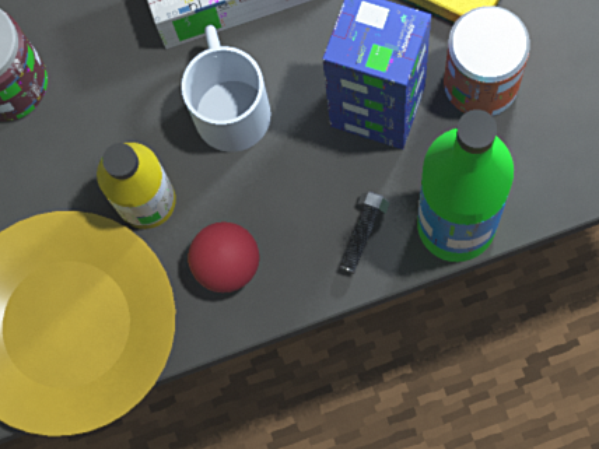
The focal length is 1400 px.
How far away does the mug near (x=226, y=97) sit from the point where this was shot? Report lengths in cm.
138.4 cm
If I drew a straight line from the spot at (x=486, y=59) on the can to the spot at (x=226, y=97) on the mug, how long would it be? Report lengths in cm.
27 cm
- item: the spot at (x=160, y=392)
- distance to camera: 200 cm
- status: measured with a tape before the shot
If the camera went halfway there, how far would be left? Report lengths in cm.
100 cm
